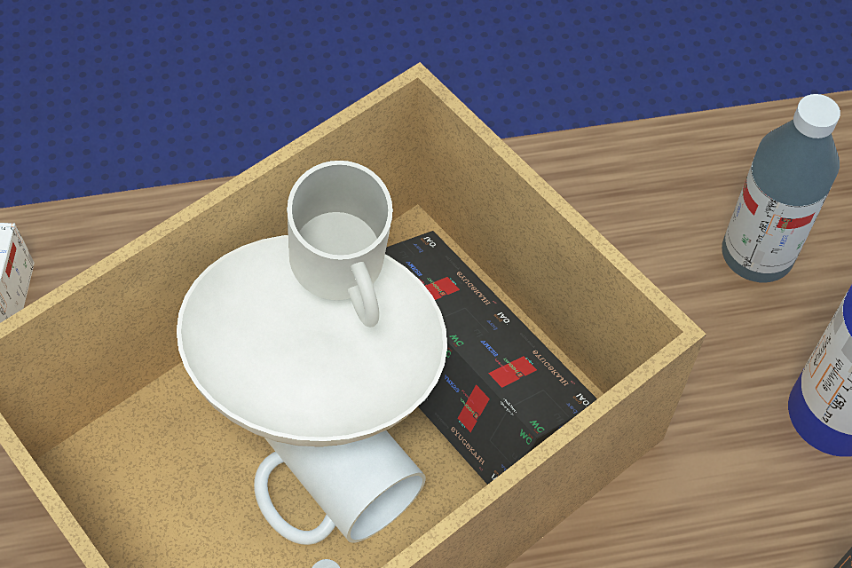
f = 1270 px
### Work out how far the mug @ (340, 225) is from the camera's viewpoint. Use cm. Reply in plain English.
Roughly 93.5 cm from the viewpoint.

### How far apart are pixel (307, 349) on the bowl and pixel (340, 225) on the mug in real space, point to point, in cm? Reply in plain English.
Roughly 9.4 cm.

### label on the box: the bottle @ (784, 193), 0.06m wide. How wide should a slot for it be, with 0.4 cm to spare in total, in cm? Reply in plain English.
That would be 6.4 cm.

